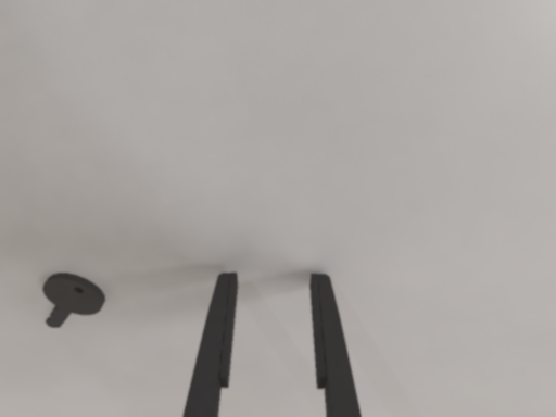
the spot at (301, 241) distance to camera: 13.5 centimetres
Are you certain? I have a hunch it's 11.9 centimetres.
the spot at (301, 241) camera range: 13.5 centimetres
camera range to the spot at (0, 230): 14.9 centimetres
